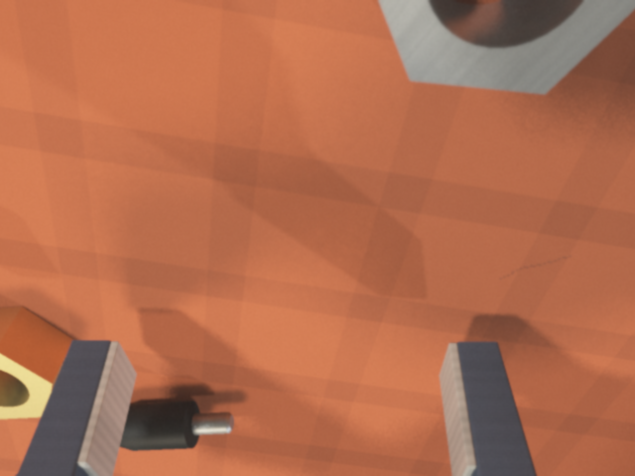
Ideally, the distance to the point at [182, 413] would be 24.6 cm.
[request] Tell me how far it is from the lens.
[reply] 15.1 cm
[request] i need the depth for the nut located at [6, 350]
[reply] 12.9 cm
